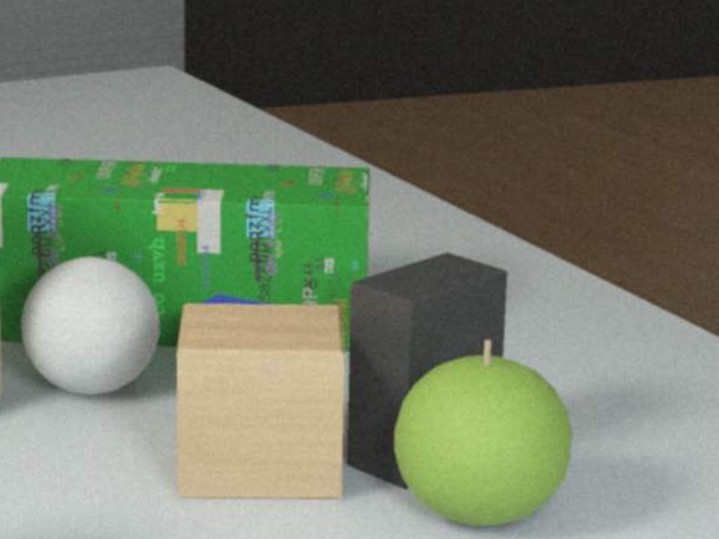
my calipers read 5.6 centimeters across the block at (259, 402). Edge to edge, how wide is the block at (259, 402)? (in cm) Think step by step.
Actual size = 5.6 cm, as given
There's nothing to calculate: the width is 5.6 cm.
